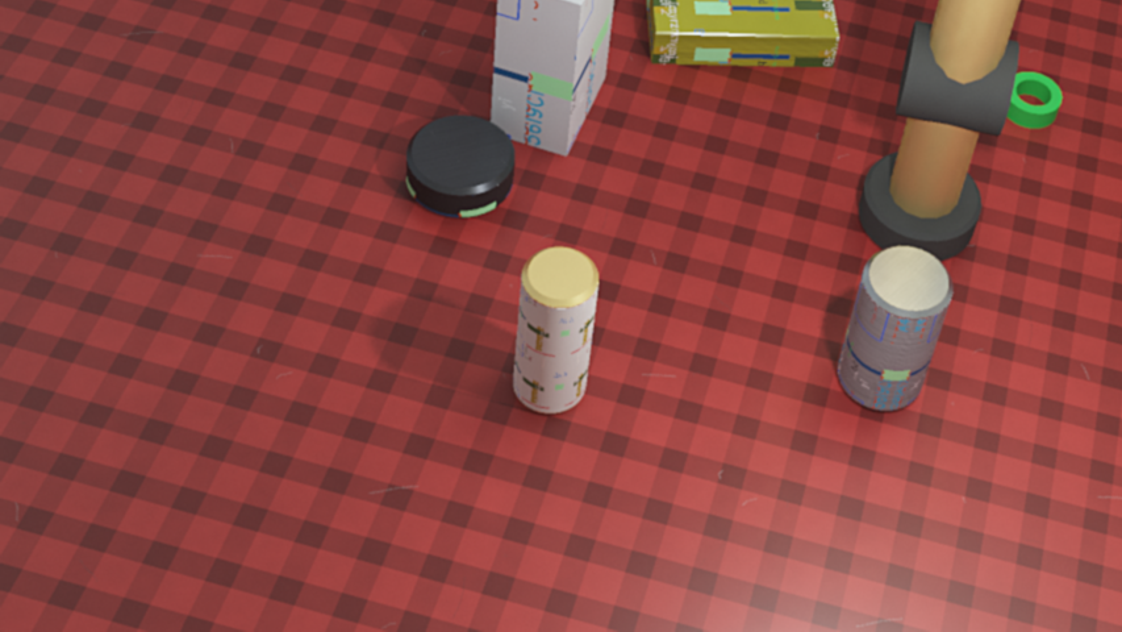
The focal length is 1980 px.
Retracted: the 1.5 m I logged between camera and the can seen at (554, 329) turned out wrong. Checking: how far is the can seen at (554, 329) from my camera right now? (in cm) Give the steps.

Physical span ≈ 5.1 cm
Endpoints: (517, 327), (591, 333)
Span in pixels = √((591 - 517)² + (333 - 327)²) = 74 px
Distance = focal length · physical span / span in pixels = 1980 · 5.1 / 74 = 136.5 cm
